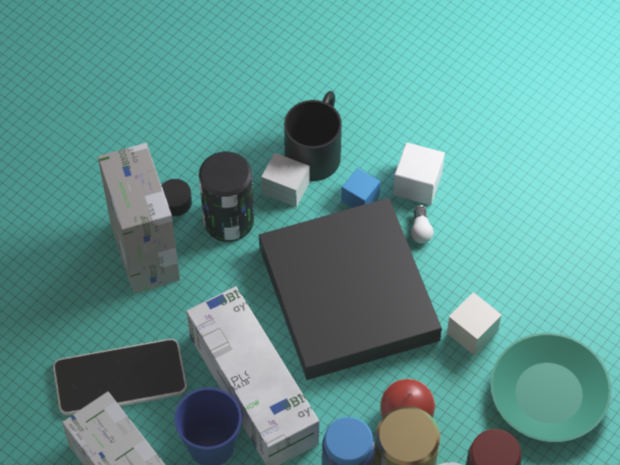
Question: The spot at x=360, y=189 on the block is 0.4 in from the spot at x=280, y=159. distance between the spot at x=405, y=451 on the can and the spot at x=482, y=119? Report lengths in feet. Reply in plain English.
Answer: 1.8 feet or so.

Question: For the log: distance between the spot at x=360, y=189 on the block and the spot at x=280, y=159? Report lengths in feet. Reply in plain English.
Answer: About 0.4 feet, going by the photo. Is 0.4 in a typo?

